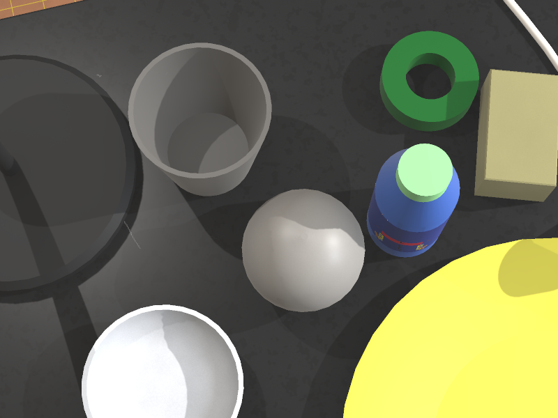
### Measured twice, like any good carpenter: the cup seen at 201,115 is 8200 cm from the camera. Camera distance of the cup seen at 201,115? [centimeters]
I think there's been a mix-up: it looks like 77.5 cm, not 8200 cm.

